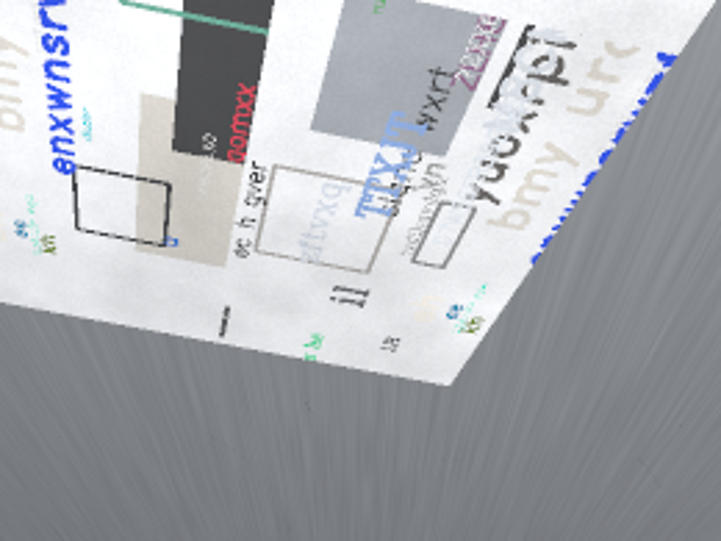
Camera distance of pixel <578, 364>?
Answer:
Roughly 9.5 inches.
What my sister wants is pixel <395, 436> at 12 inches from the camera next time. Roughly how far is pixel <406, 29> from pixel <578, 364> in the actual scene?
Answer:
Roughly 5.1 inches.
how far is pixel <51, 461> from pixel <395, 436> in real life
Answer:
Roughly 6.2 inches.
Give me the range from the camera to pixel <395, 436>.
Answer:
Roughly 11 inches.
